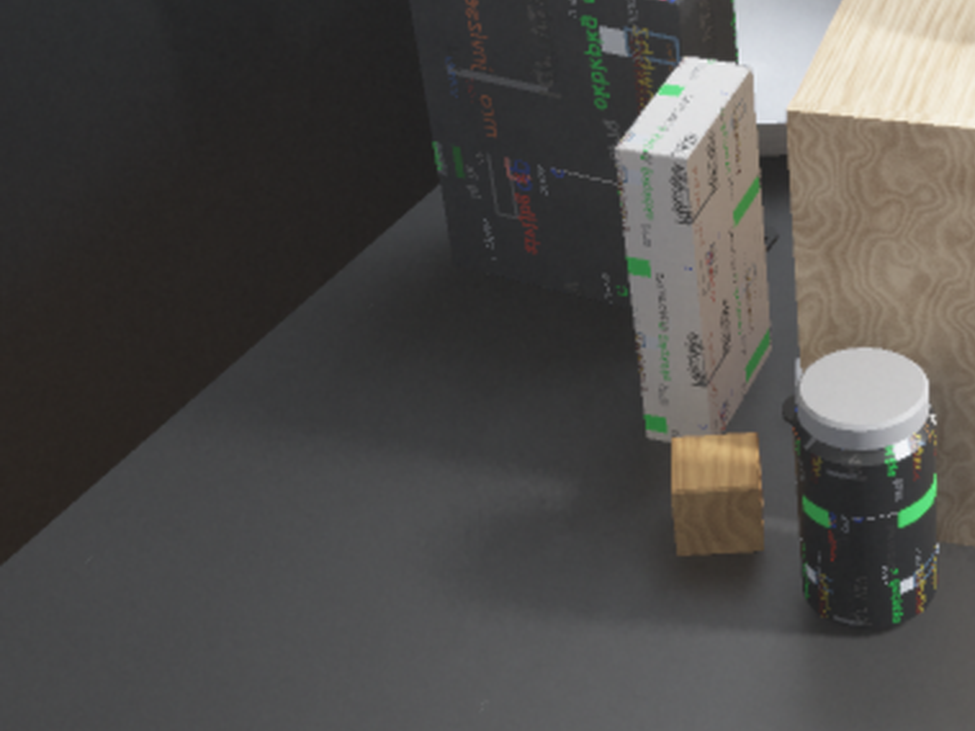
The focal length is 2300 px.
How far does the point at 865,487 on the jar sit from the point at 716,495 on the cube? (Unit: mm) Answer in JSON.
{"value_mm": 110}
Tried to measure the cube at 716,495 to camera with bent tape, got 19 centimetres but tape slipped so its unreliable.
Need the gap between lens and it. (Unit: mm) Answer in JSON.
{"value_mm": 1114}
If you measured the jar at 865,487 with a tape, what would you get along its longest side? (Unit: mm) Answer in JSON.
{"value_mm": 134}
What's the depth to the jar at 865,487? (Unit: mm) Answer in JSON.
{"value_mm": 1030}
